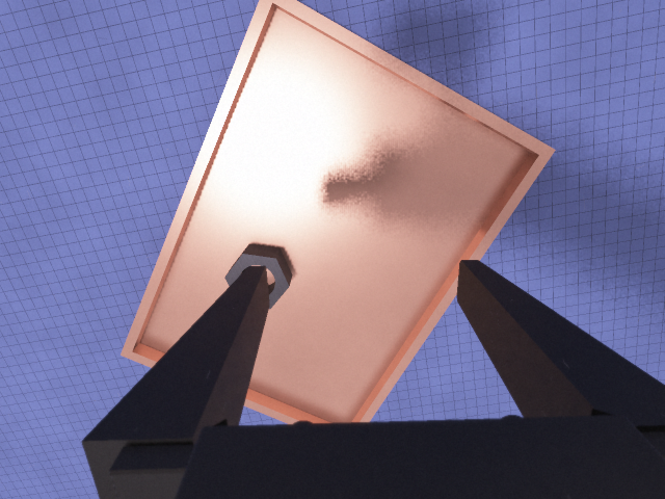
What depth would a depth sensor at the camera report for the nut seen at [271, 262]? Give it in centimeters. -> 27.3 cm
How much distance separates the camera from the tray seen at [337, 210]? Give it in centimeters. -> 28.1 cm
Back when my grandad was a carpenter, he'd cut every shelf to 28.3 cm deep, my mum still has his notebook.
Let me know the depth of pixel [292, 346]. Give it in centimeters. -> 31.9 cm
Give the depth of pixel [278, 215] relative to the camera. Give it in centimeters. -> 28.3 cm
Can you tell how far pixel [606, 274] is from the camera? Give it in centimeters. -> 29.8 cm
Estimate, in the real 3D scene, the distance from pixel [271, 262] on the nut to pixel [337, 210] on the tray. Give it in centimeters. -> 5.7 cm
